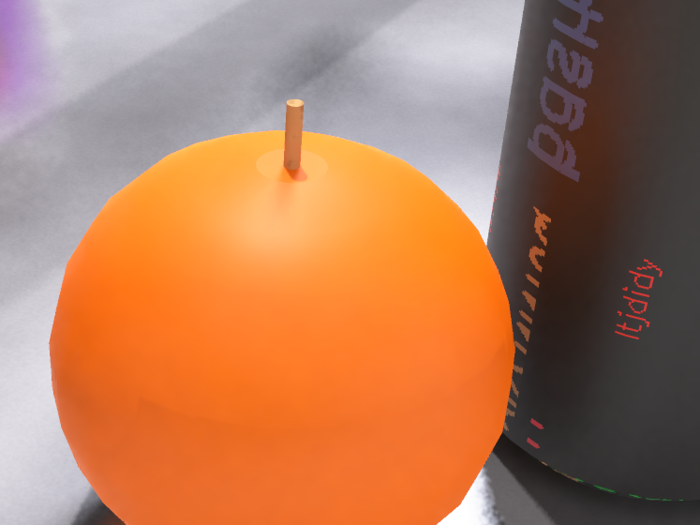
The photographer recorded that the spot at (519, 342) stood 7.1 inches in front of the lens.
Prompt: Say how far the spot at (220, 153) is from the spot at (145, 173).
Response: Straight line: 0.4 inches.

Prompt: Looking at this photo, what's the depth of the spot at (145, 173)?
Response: The camera is 6.1 inches from the spot at (145, 173).

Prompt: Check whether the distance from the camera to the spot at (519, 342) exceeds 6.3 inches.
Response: Yes

